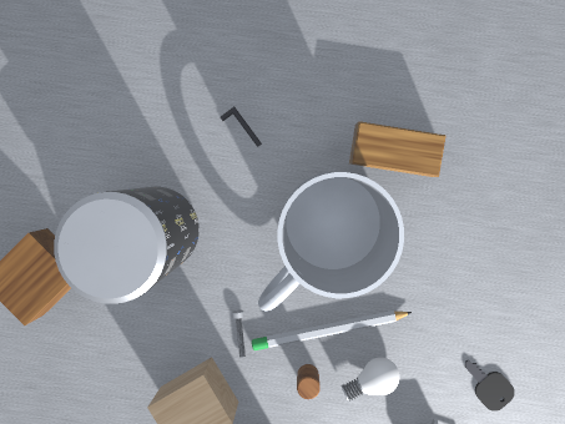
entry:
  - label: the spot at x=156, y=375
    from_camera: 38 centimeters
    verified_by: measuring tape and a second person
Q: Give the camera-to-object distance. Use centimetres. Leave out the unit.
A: 38
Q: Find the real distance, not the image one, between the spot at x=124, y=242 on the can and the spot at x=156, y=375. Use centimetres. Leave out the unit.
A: 14
